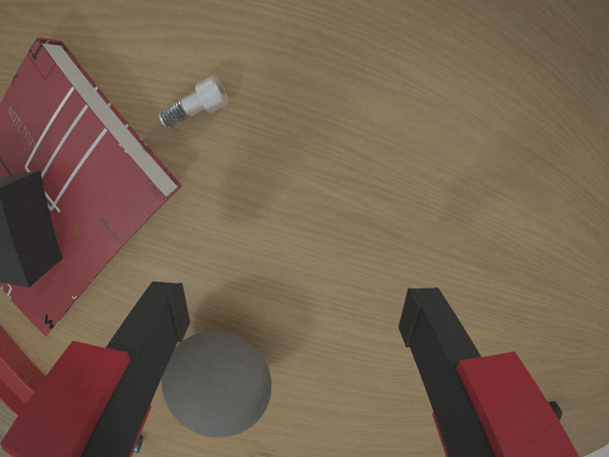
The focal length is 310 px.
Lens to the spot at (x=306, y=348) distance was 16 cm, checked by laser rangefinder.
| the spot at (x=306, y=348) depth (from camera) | 16 cm. |
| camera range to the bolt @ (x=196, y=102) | 10 cm. |
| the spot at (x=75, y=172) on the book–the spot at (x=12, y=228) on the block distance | 3.6 cm. |
